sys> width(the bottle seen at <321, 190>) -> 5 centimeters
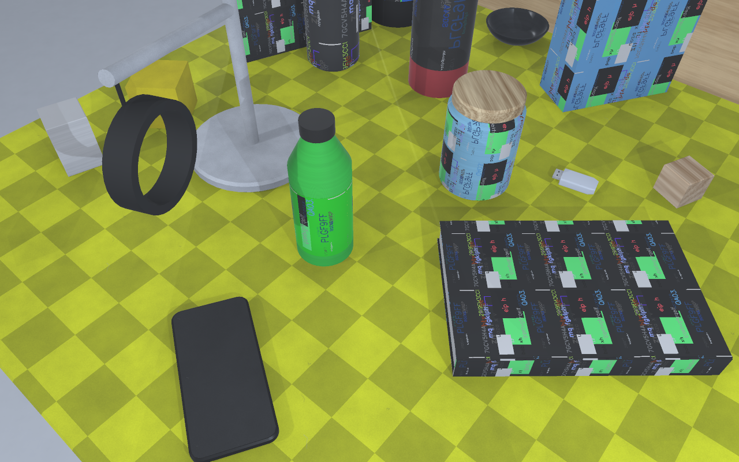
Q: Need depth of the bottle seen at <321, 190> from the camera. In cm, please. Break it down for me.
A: Actual size ≈ 5.0 cm, as given
Endpoints: (289, 187), (351, 186)
Size in the image = sqrt((351 - 289)^2 + (187 - 186)^2) = 62 px
Focal length ≈ 600 px
Depth = focal length * actual size / size in the image = 600 * 5.0 / 62 = 48.4 cm
